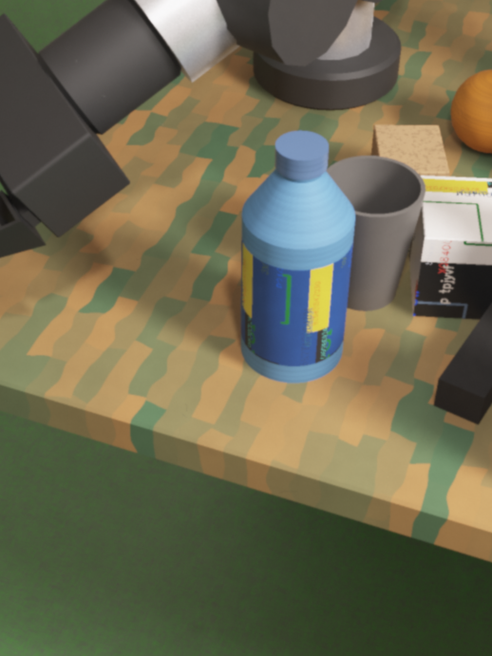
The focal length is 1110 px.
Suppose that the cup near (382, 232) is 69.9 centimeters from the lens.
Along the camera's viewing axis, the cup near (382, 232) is 69.9 centimeters out.
